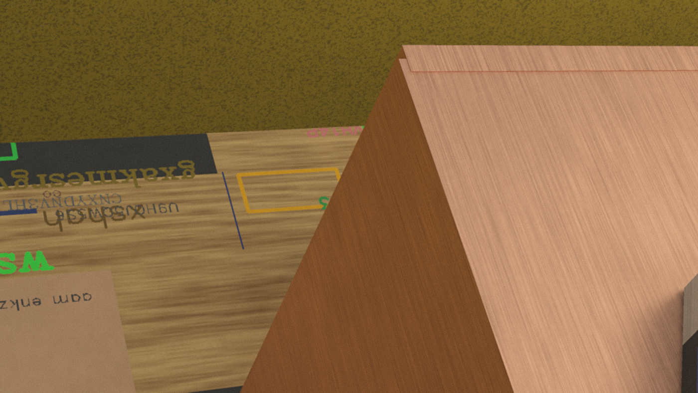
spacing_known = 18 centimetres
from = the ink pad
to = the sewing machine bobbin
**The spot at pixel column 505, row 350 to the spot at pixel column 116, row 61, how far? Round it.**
About 83 centimetres

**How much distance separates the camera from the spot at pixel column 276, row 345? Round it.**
About 68 centimetres

